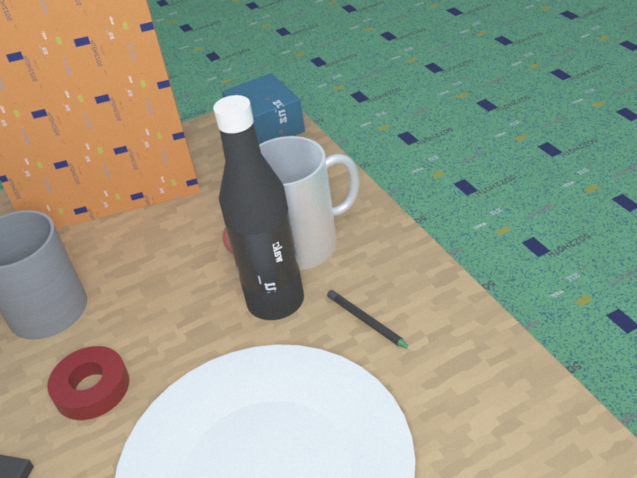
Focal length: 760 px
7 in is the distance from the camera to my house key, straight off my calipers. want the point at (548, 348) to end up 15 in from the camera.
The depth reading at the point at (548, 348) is 62 in.
